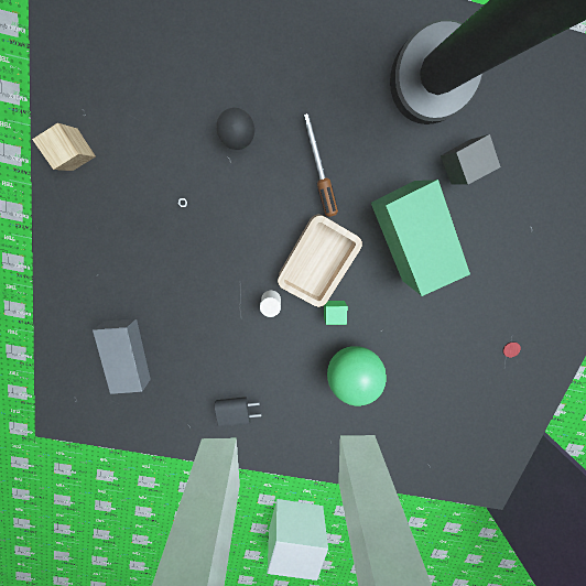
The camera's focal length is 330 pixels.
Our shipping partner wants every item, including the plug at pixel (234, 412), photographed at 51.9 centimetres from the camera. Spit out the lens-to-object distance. 44.8 centimetres
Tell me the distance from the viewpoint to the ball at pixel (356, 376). 38 centimetres
